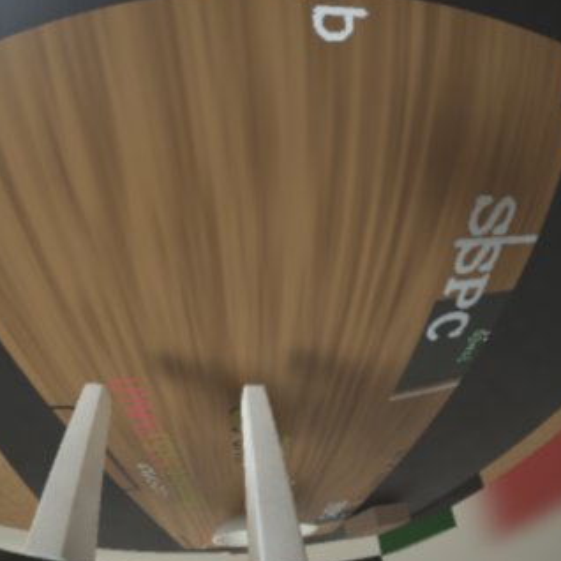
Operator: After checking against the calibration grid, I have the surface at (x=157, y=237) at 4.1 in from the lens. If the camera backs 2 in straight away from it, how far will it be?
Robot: 6.1 in
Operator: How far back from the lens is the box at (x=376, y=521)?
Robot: 14.9 in
